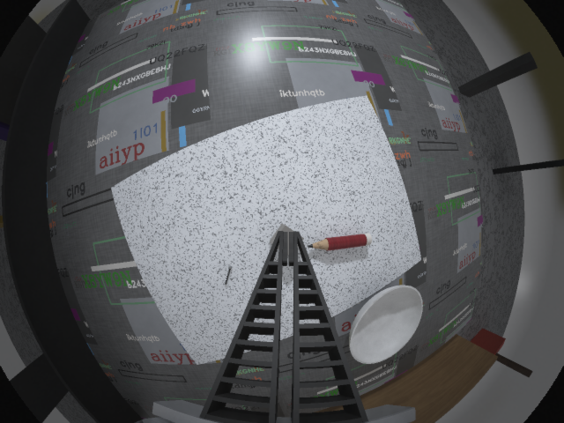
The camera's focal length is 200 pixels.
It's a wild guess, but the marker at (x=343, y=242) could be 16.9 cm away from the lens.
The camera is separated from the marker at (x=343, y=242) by 26.2 cm.
